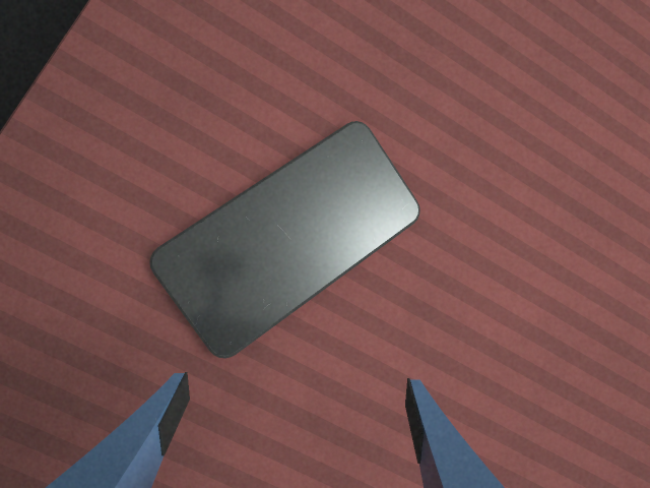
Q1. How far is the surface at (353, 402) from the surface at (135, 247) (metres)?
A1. 0.163

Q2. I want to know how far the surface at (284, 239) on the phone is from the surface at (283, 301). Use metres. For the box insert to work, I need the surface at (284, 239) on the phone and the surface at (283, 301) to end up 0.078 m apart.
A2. 0.037

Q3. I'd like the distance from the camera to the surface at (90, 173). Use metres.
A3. 0.265

